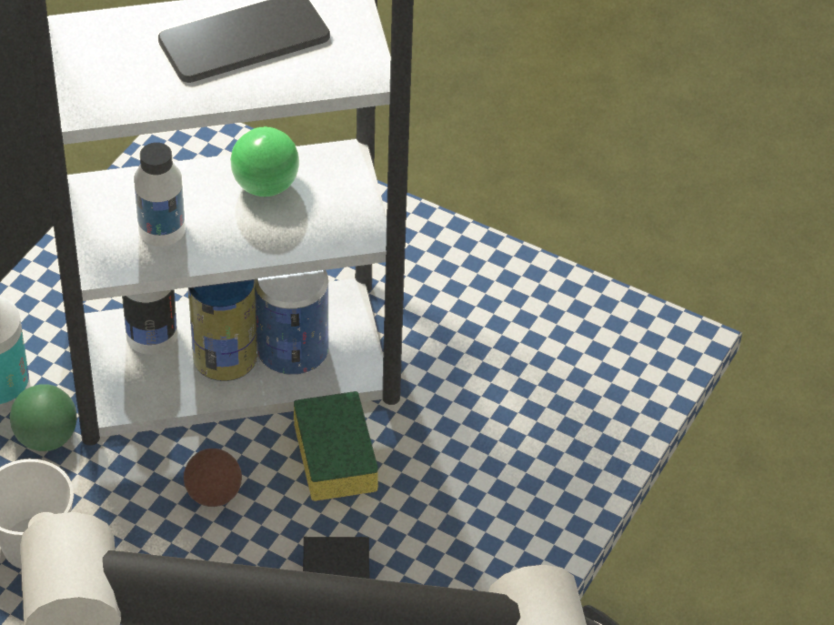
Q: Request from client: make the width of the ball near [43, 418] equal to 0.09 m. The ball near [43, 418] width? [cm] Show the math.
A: Depth ≈ 218.7 cm
Opposite edges: (10, 417), (76, 417)
Span in pixels = 76 - 10 = 66 px
Focal length ≈ 2220 px
True span = depth * span in pixels / focal length = 218.7 * 66 / 2220 = 6.5 cm
